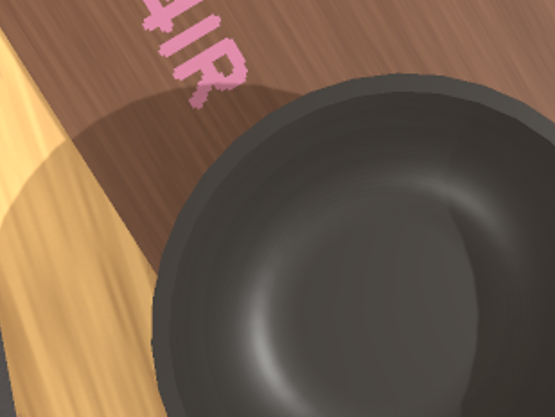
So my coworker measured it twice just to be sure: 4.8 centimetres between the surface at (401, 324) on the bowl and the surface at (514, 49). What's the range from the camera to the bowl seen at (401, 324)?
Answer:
Approximately 18 centimetres.
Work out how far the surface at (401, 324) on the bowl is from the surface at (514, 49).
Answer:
4.8 centimetres.
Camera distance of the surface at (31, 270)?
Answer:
Approximately 18.2 centimetres.
